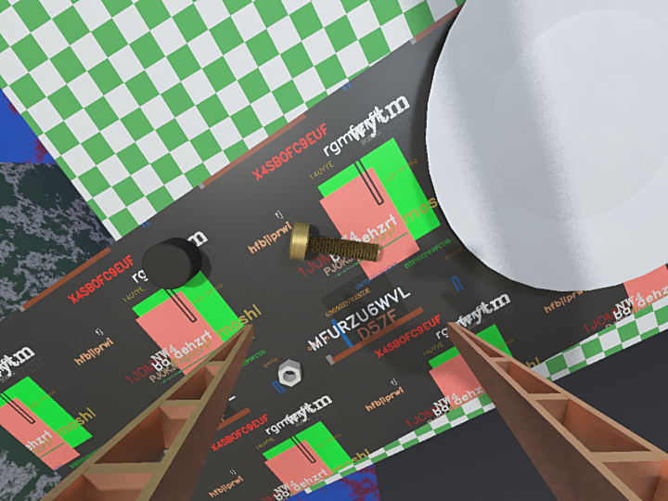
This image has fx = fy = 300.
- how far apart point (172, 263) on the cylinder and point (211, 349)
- ~9.5 cm
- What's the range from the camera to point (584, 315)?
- ~28.8 cm
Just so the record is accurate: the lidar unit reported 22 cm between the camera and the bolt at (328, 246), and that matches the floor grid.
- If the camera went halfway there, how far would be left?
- 11 cm
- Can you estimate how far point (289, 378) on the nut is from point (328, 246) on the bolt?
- ~12.5 cm
